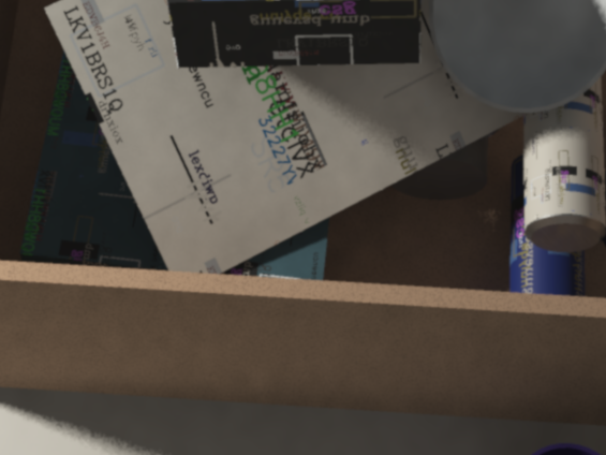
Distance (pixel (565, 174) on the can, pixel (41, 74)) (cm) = 43.5
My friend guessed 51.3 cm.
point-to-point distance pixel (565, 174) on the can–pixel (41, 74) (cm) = 43.5
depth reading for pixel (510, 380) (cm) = 106.8
